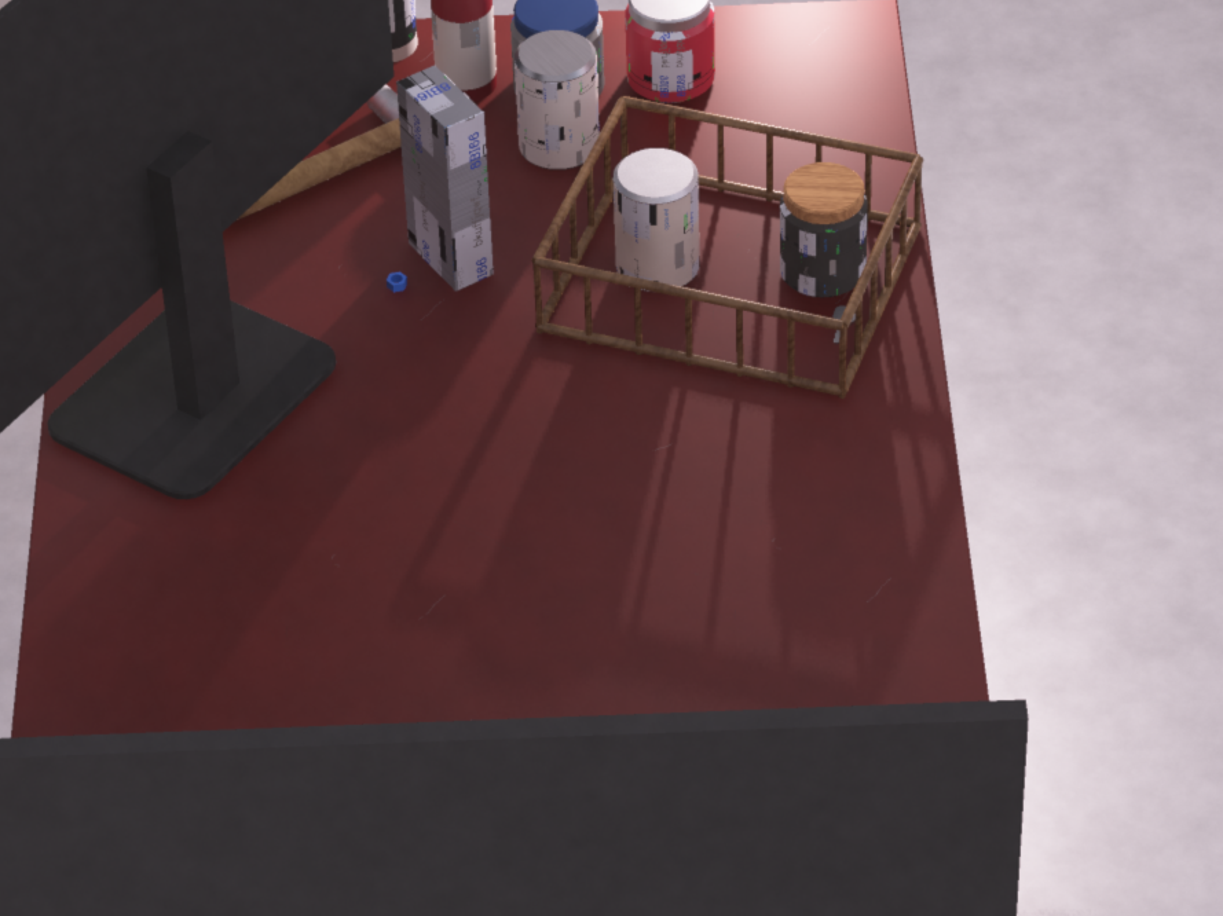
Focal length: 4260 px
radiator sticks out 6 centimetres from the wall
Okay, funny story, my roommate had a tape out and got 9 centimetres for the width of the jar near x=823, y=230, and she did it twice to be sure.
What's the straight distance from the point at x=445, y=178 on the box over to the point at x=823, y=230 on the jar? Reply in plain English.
It comes to 40 centimetres.
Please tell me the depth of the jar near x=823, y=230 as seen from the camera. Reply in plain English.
Depth: 449 centimetres.
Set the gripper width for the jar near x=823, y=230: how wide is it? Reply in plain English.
No need to estimate: it's 9 centimetres.
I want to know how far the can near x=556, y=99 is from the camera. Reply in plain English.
It's 467 centimetres away.
